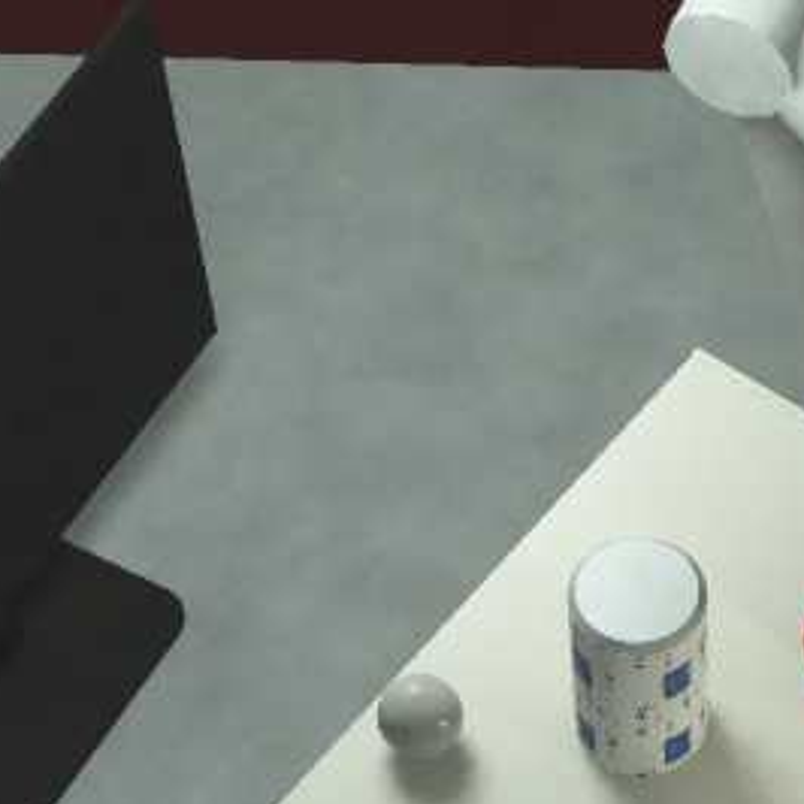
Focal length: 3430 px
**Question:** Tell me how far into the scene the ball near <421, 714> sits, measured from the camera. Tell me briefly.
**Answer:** 1.67 metres or so.

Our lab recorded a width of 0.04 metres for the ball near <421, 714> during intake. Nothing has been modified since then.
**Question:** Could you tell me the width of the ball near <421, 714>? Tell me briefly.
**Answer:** Using the given value, 0.04 metres.

